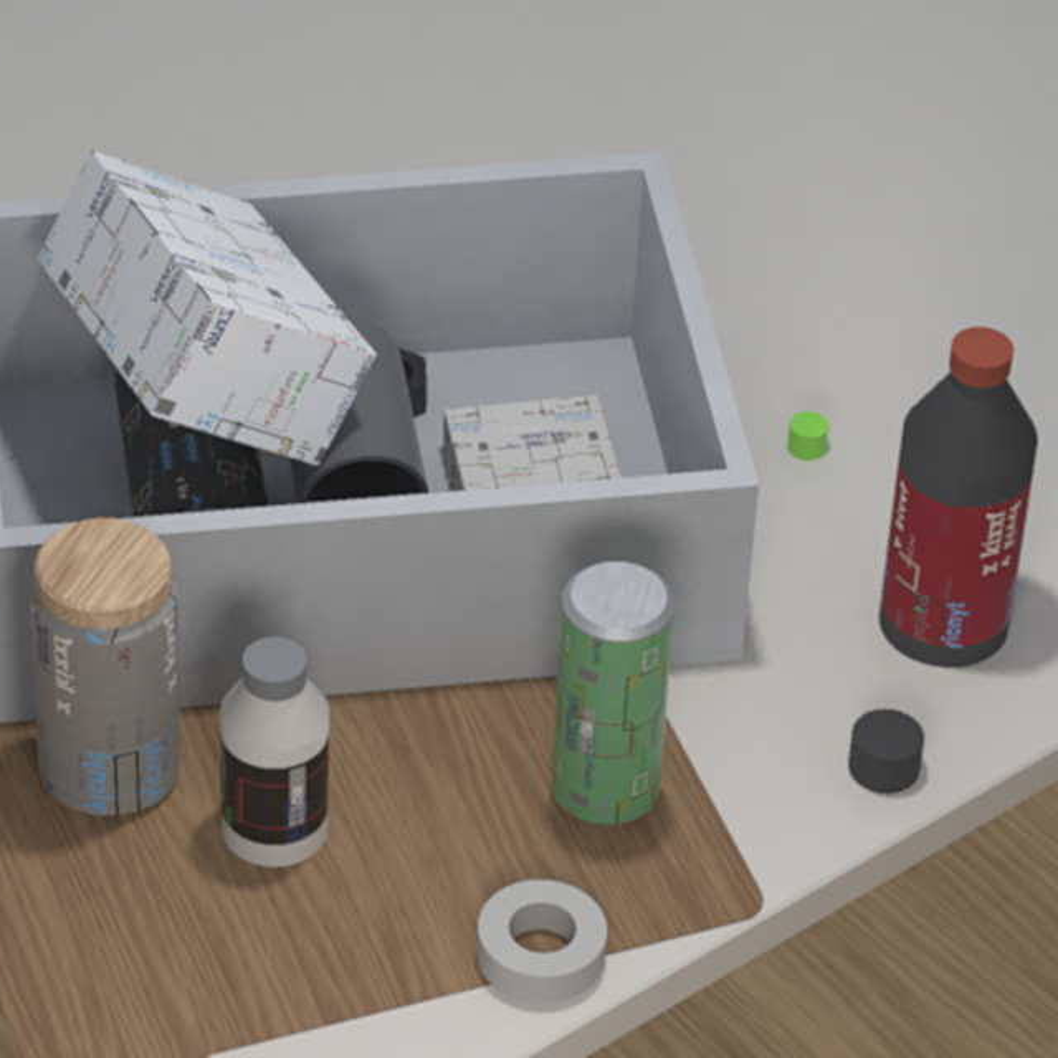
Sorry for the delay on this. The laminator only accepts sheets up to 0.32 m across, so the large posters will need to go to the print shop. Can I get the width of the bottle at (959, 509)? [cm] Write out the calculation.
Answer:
Distance ≈ 223.6 cm
Edge pixels: (895, 487), (1026, 506)
Span in pixels = √((1026 − 895)² + (506 − 487)²) = 132 px
Focal length ≈ 4560 px
Real span = distance × span in pixels ÷ focal length = 223.6 × 132 ÷ 4560 = 6.5 cm
